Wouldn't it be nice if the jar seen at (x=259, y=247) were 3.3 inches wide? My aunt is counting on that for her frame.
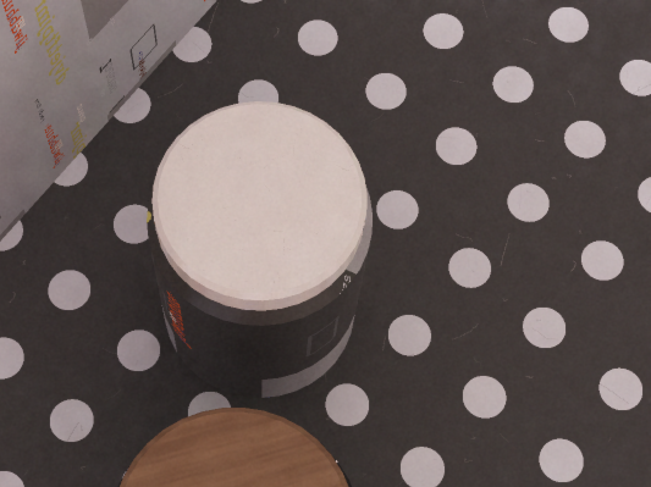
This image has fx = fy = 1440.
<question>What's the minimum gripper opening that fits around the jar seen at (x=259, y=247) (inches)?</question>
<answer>3.1 inches</answer>
